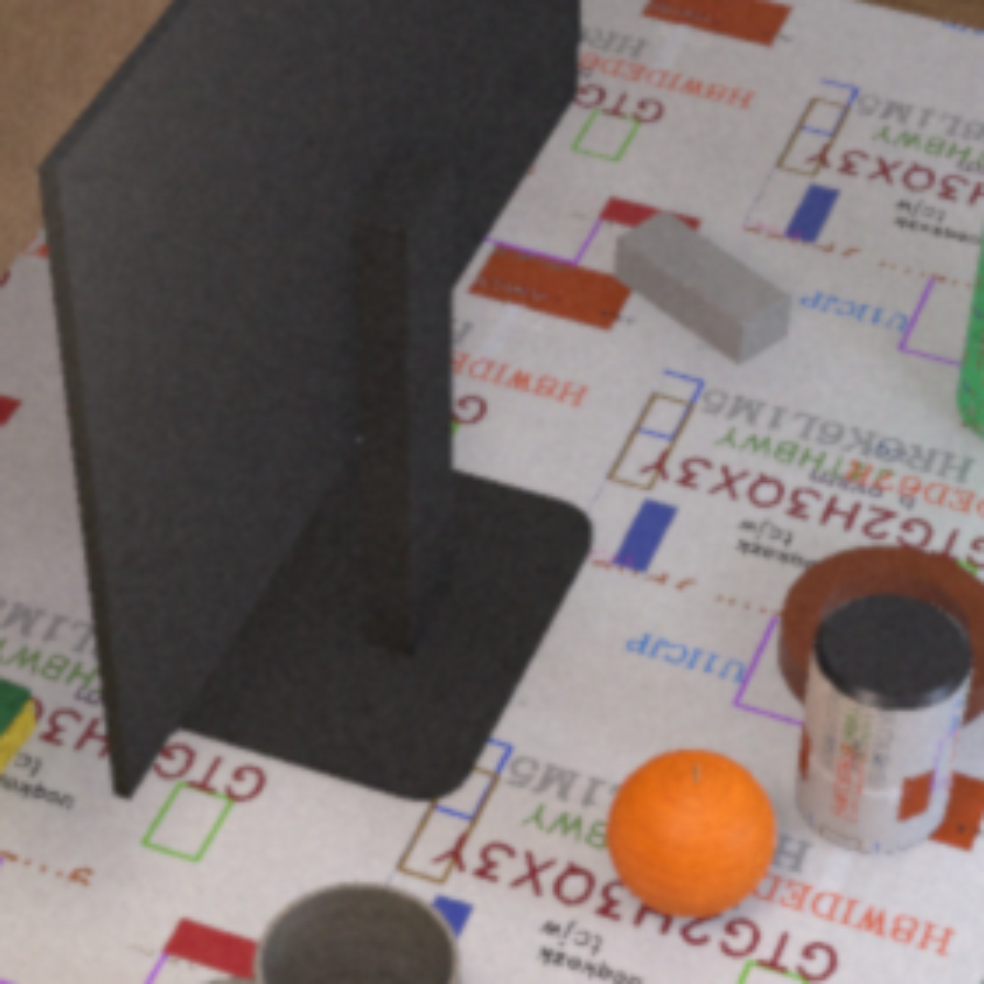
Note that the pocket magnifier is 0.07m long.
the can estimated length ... 0.12m
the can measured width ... 0.07m
